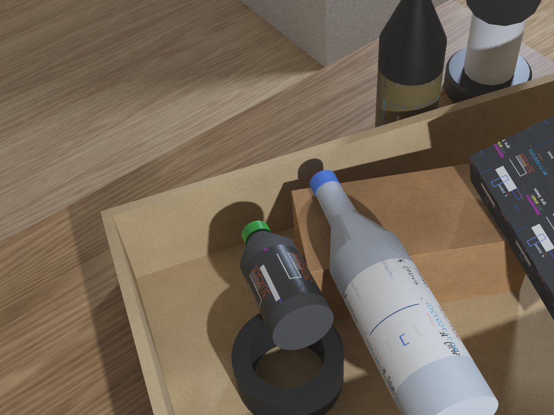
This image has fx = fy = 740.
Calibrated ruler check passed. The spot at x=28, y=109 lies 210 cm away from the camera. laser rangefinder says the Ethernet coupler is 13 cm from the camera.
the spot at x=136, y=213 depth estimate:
73.4 cm
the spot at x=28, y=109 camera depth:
210 cm
